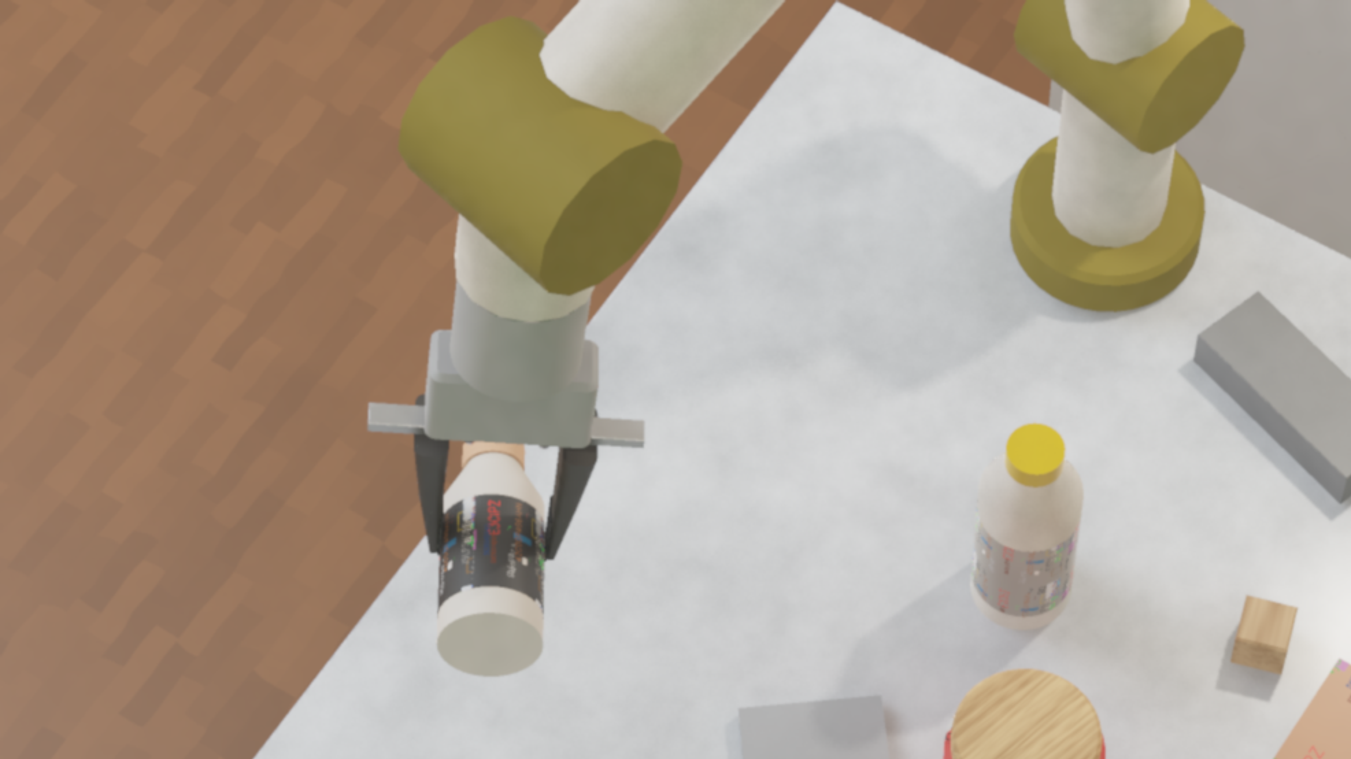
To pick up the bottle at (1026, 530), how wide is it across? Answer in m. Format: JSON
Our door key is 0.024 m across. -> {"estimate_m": 0.05}
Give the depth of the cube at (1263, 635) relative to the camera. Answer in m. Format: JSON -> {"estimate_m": 2.02}
